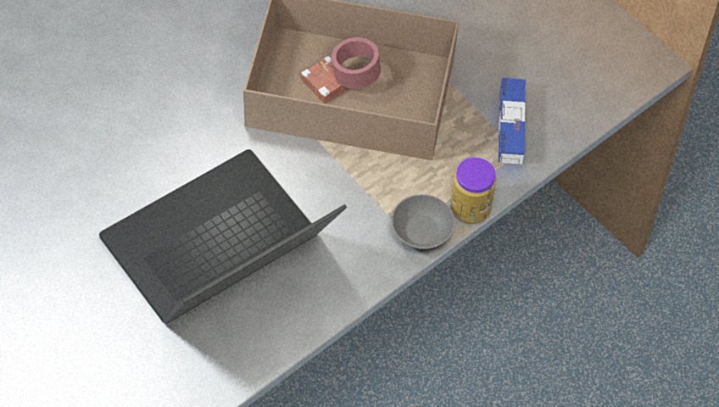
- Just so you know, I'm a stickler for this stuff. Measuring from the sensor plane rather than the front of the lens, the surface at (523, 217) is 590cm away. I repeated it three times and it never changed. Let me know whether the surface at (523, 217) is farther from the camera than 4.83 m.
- yes
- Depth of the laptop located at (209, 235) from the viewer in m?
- Relative to the camera, the laptop located at (209, 235) sits at a depth of 4.64 m.
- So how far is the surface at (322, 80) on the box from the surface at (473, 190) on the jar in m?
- Measured point to point, the surface at (322, 80) on the box and the surface at (473, 190) on the jar are 0.58 m apart.
